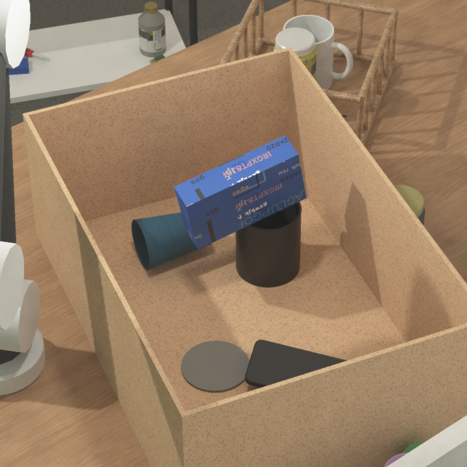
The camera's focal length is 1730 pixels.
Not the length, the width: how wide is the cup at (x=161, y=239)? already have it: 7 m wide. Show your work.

7 m can't be right, so I'll go by the picture.
Depth ≈ 241.7 cm
Edges: (153, 217), (171, 260)
Apparent span = √((171 − 153)² + (260 − 217)²) = 47 px
Actual span = depth × apparent span ÷ focal length = 241.7 × 47 ÷ 1730 = 6.6 cm
